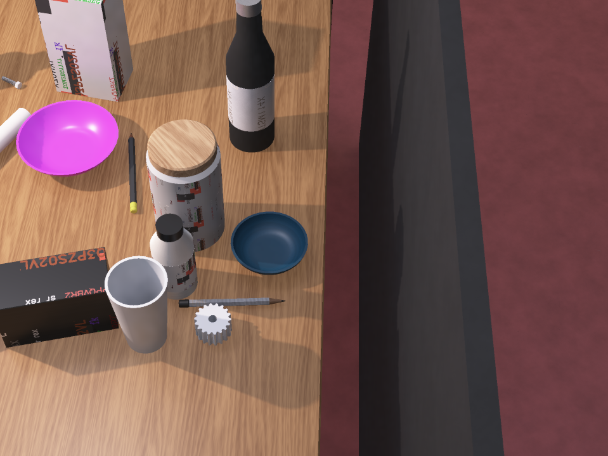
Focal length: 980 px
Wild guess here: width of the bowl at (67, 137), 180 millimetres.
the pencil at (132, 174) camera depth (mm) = 1251
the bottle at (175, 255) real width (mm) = 46
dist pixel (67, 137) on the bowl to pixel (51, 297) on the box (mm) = 314
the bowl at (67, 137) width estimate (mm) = 132
